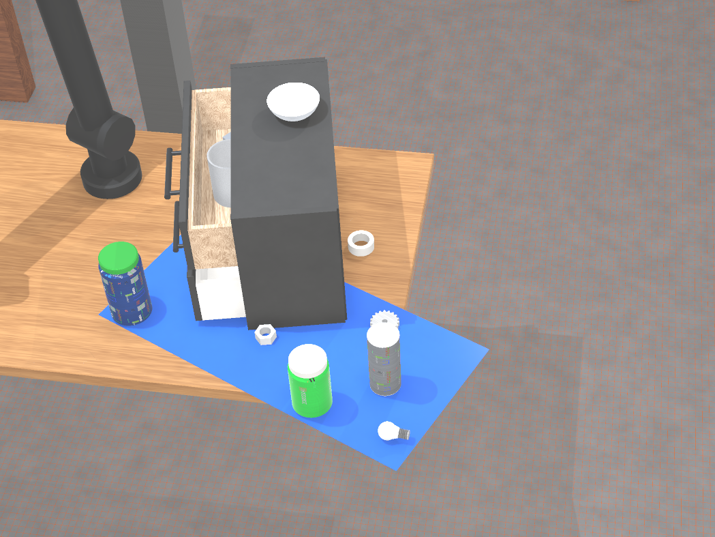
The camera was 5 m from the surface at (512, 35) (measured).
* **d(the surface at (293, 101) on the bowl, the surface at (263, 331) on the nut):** 0.5 m.
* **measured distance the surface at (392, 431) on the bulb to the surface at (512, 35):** 2.7 m.
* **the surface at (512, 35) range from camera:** 5 m.
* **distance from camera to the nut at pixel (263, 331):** 2.8 m.
